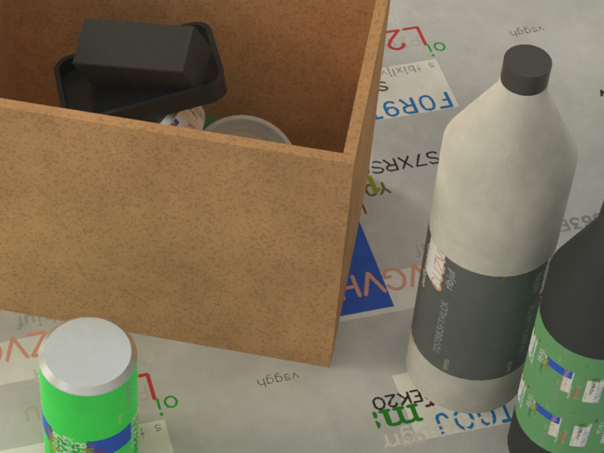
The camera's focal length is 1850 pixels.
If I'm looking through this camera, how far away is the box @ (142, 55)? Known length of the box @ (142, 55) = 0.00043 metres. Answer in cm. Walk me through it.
0.00043 metres can't be right, so I'll go by the picture.
True size ≈ 9.6 cm
Edge pixels: (76, 49), (208, 61)
Size in pixels = √((208 − 76)² + (61 − 49)²) = 133 px
Depth = focal length × true size / size in pixels = 1850 × 9.6 / 133 = 133.5 cm
